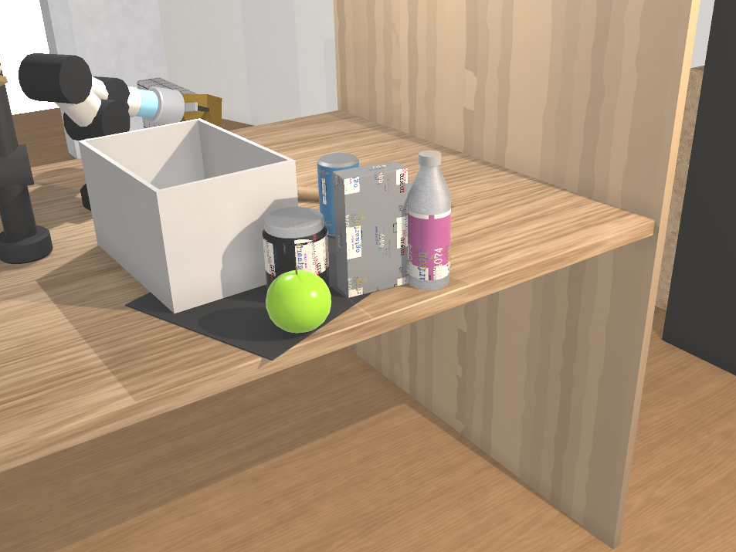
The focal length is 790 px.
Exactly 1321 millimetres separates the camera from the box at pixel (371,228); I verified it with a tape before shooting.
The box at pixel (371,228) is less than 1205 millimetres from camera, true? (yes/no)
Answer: no
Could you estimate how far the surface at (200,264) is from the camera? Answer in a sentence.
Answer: The camera is 1318 millimetres from the surface at (200,264).
